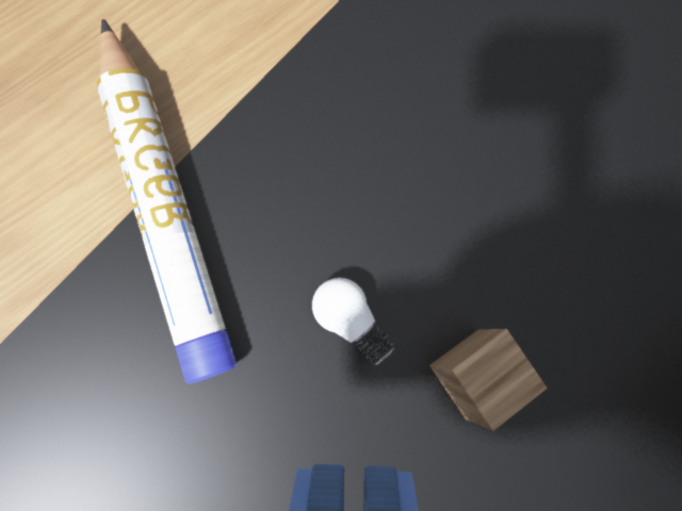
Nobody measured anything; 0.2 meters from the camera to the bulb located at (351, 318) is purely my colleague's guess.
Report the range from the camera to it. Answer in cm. 17.7 centimeters
